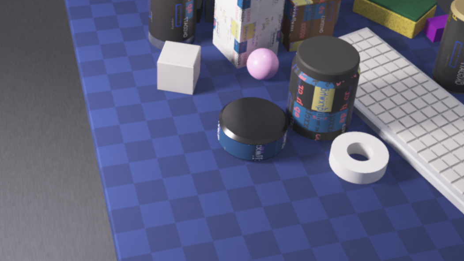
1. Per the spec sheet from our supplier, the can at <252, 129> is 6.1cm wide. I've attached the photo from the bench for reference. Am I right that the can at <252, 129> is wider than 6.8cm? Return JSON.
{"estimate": false}
